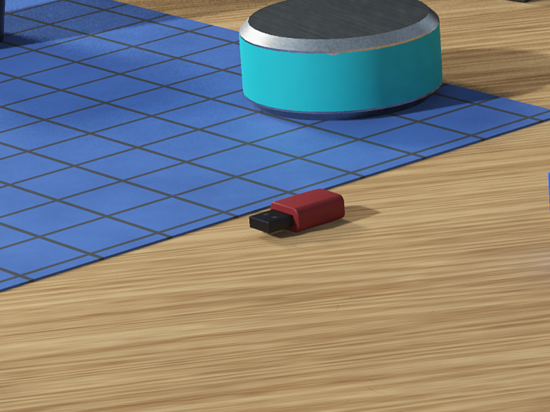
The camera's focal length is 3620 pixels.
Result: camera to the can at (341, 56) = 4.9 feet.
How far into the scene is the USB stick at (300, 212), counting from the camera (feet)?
4.5 feet.

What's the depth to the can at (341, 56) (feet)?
It's 4.9 feet away.

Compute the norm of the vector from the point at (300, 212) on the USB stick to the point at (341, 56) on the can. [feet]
0.5 feet

